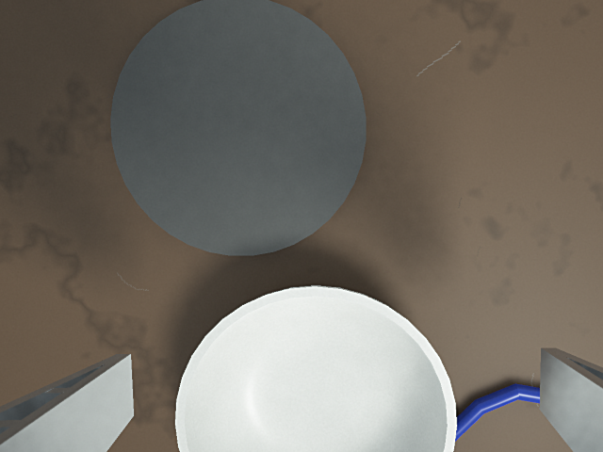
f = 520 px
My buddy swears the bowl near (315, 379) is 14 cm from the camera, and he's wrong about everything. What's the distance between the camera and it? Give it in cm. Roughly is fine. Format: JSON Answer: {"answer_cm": 19}
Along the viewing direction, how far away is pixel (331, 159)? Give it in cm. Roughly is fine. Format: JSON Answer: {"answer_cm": 18}
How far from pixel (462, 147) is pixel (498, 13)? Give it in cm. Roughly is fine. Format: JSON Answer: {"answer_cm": 5}
